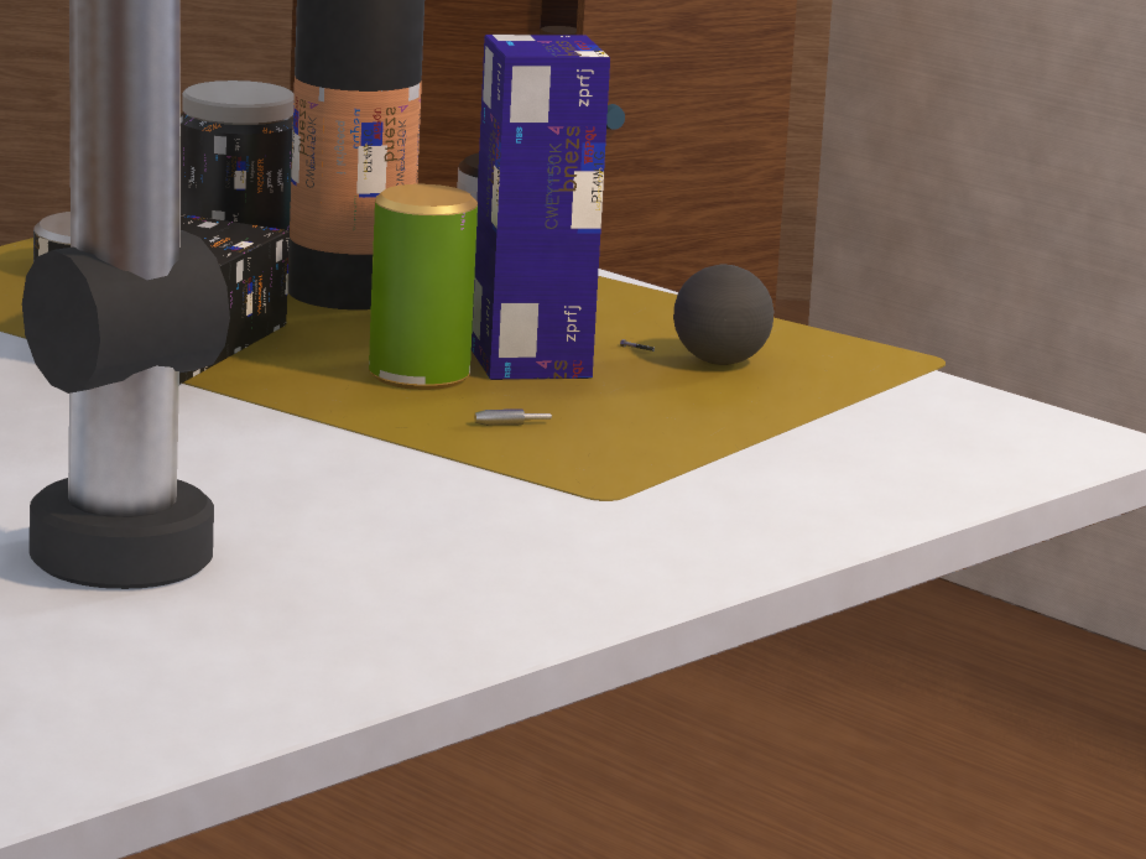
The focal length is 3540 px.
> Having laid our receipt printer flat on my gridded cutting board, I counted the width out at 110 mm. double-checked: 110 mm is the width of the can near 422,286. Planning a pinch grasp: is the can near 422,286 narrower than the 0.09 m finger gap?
no
